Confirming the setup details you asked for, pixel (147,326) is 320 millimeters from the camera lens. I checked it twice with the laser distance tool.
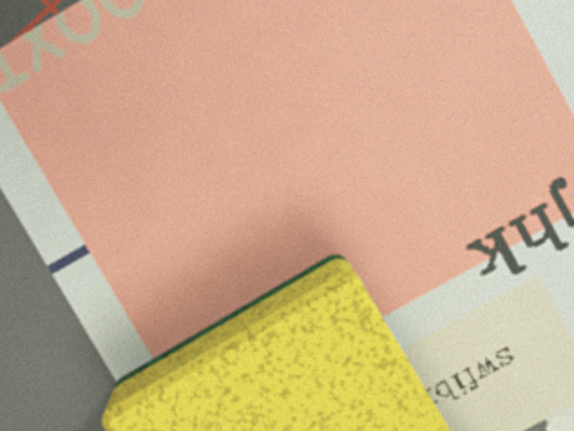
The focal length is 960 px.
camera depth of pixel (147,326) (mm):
320
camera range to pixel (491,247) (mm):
323
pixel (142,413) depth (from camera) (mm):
286
